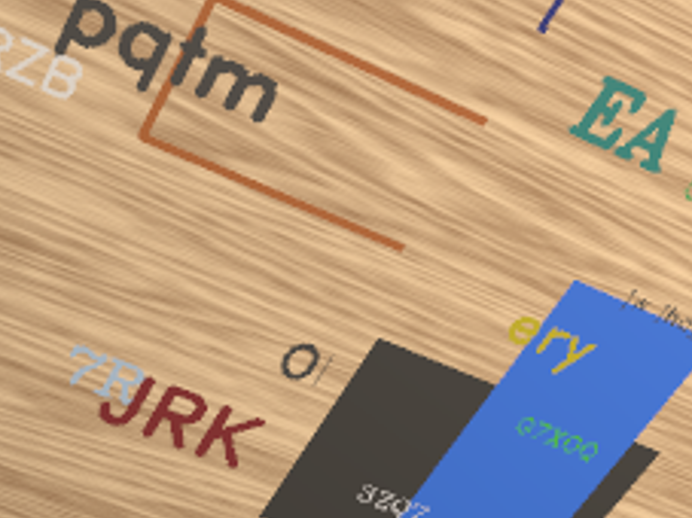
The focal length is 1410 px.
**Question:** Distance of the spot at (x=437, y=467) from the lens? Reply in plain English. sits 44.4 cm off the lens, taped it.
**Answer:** Depth: 44.4 cm.

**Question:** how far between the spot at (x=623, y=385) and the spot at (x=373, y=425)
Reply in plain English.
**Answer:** 7.6 cm

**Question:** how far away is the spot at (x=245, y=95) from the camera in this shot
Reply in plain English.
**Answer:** It's 37.2 cm away.

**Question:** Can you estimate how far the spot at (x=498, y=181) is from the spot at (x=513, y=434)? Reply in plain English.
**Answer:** Straight line: 8.9 cm.

